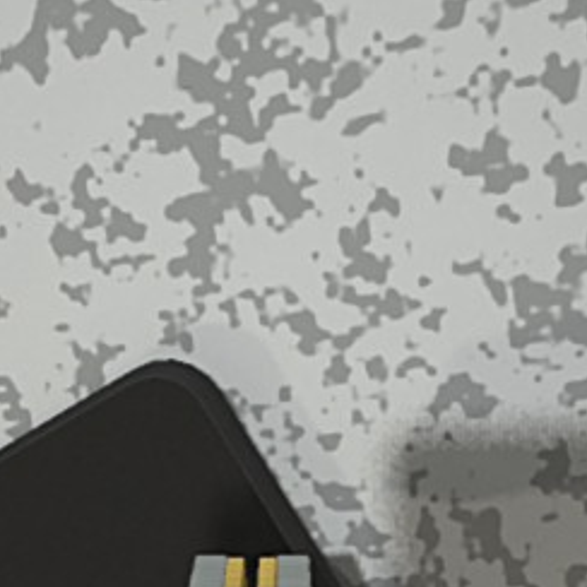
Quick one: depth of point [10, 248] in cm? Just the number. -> 14
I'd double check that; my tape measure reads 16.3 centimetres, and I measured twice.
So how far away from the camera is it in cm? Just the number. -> 16.3
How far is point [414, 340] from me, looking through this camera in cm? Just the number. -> 15.2
